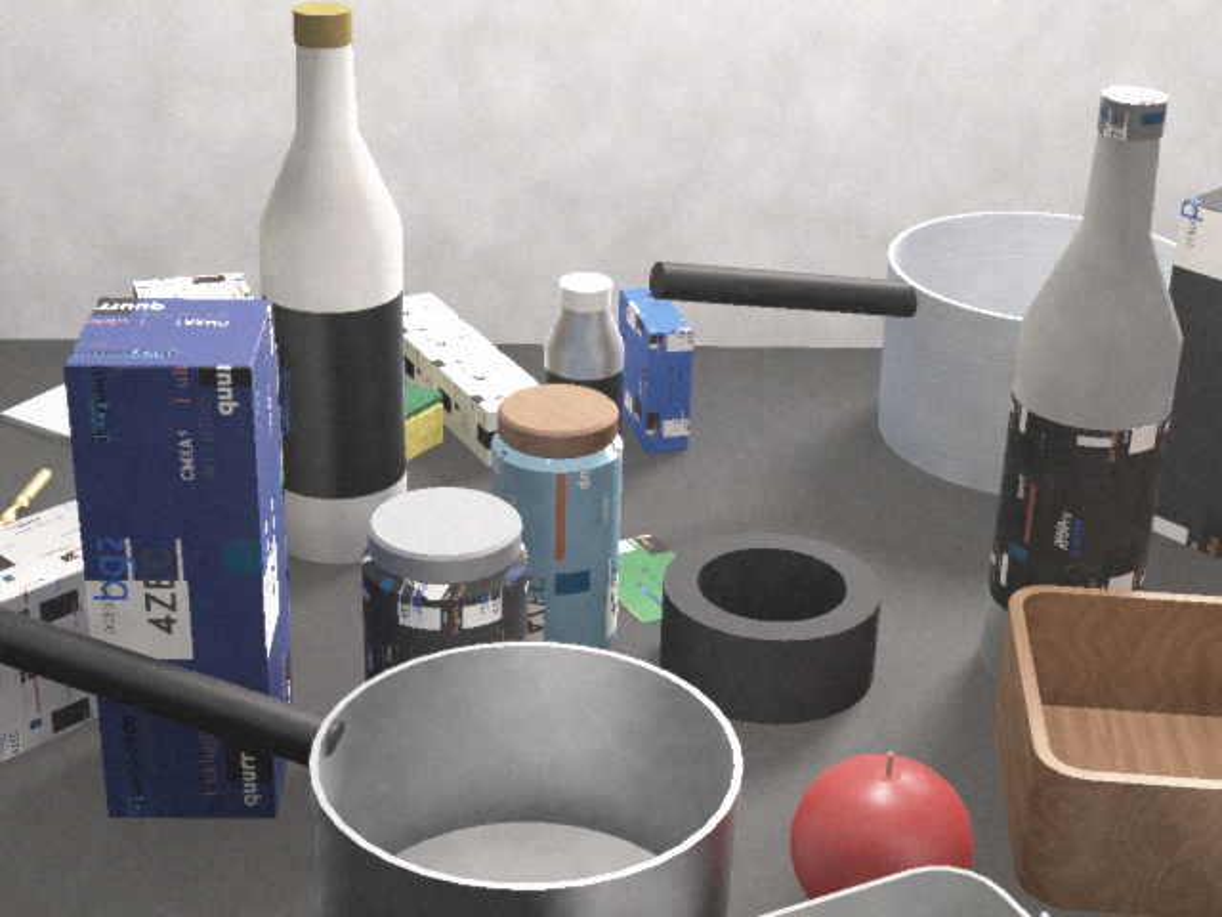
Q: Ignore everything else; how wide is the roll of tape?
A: 10.7 cm.
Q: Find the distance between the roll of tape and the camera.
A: 97.6 cm.
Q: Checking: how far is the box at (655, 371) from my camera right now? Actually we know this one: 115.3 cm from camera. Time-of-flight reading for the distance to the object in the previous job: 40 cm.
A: 115.3 cm.
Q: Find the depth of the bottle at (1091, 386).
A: 88.1 cm.
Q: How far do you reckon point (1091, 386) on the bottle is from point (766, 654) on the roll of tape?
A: 18.5 cm.
